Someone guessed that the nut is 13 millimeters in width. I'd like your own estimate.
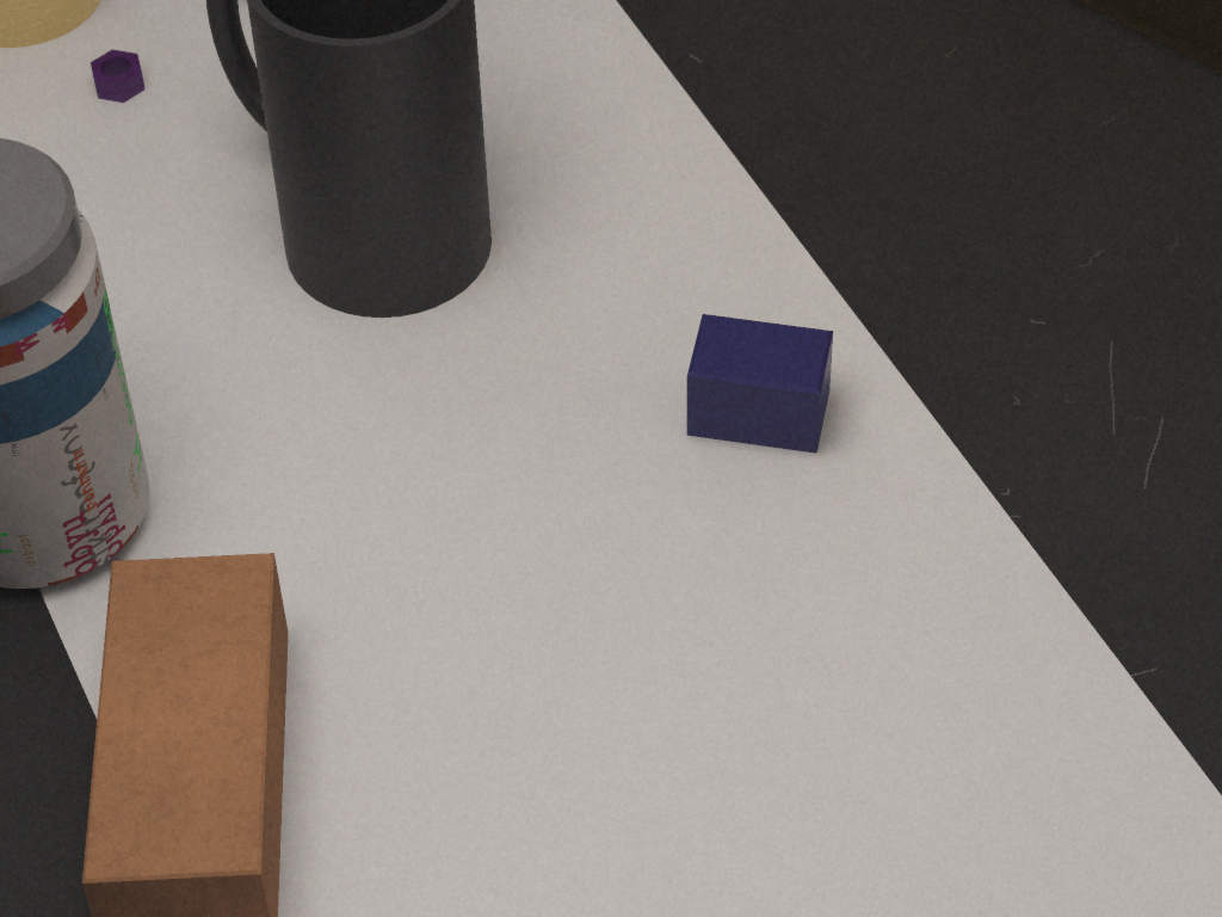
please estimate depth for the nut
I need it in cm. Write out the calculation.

Physical size ≈ 1.5 cm
Edges: (95, 80), (140, 71)
Size in pixels = √((140 - 95)² + (80 - 71)²) = 46 px
Focal length ≈ 2740 px
Distance = focal length × physical size / size in pixels = 2740 × 1.5 / 46 = 89.3 cm
